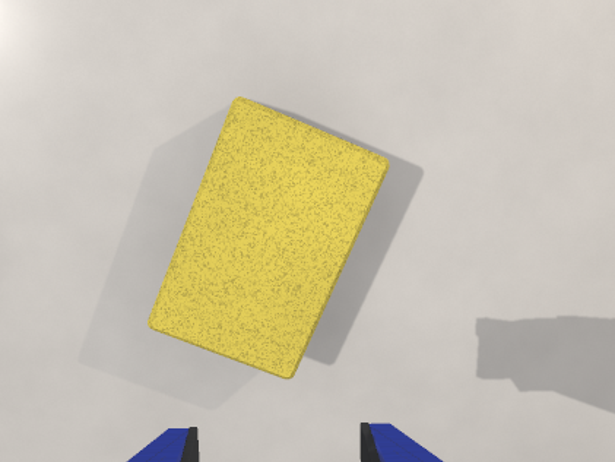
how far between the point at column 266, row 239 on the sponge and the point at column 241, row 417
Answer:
109 millimetres
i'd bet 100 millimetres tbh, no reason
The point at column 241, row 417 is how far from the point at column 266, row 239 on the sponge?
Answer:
109 millimetres
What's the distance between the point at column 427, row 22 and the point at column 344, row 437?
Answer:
207 millimetres
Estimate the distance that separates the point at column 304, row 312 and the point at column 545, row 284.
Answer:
126 millimetres
